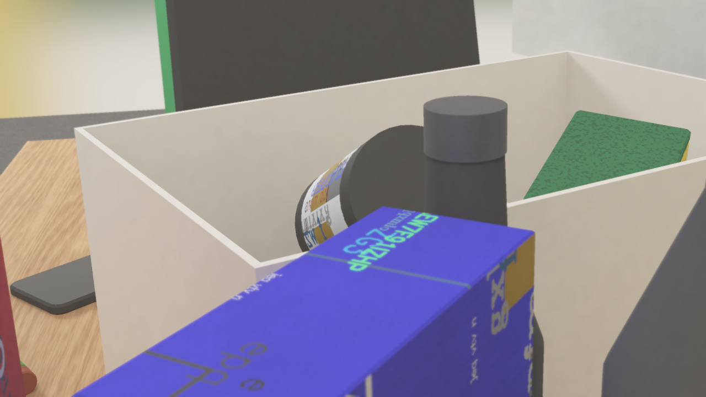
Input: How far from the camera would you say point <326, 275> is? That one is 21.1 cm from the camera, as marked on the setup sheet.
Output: That's 21.1 cm.
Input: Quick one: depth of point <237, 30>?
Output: Depth: 82 cm.
